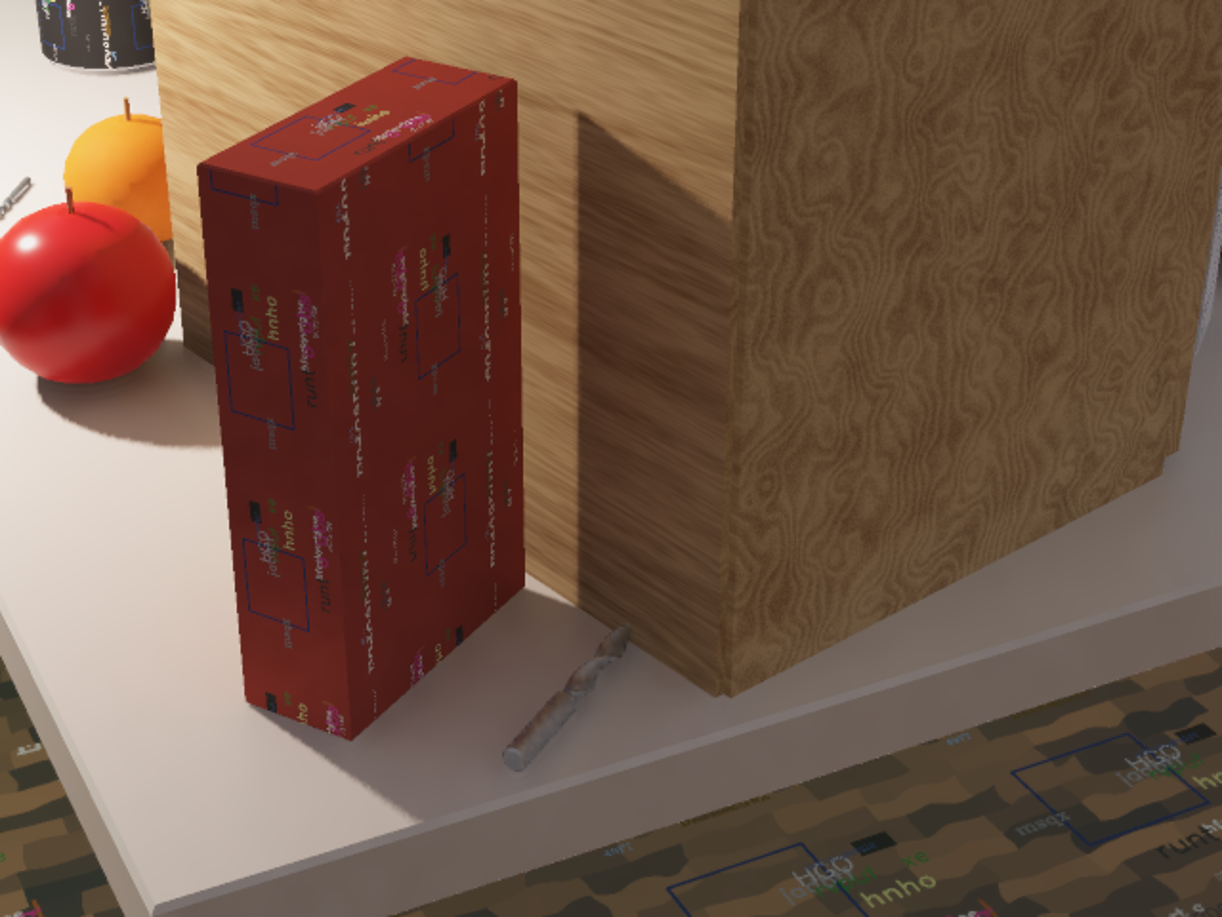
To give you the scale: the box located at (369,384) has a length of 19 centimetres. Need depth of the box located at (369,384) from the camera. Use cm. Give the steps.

Actual size ≈ 19.0 cm, as given
Edges: (355, 82), (372, 720)
Size in pixels = √((372 − 355)² + (720 − 82)²) = 638 px
Focal length ≈ 2250 px
Distance from the camera = focal length × actual size ÷ size in pixels = 2250 × 19.0 ÷ 638 = 67.0 cm
